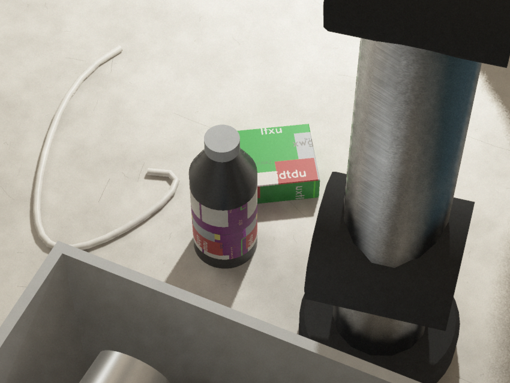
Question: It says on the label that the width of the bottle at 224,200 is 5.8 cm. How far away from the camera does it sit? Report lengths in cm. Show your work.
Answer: Physical size ≈ 5.8 cm (from the question)
Endpoints: (190, 196), (257, 196)
Apparent size = 257 − 190 = 67 px
Focal length ≈ 1310 px
Depth = focal length × physical size ÷ apparent size = 1310 × 5.8 ÷ 67 = 113.4 cm
